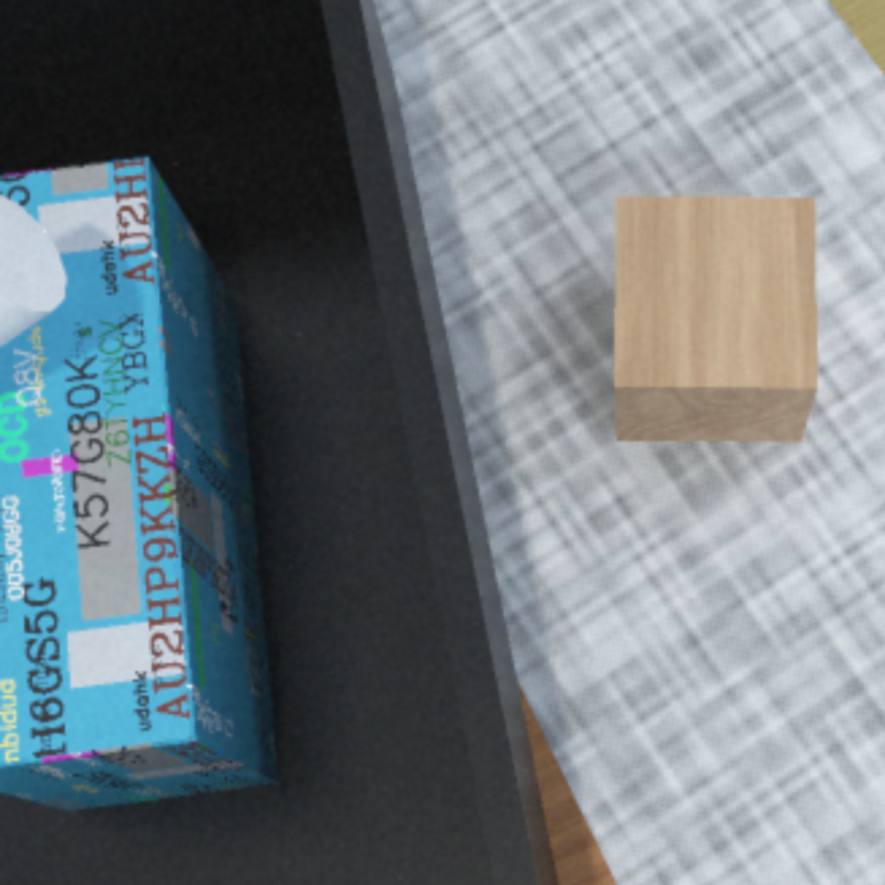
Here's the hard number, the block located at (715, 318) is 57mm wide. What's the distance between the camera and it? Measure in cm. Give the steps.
True size: about 5.7 cm (from the question)
Opposite edges: (615, 318), (815, 318)
Apparent size = 815 - 615 = 200 px
Focal length: about 1930 px
Depth = focal length * true size / apparent size = 1930 * 5.7 / 200 = 55.0 cm
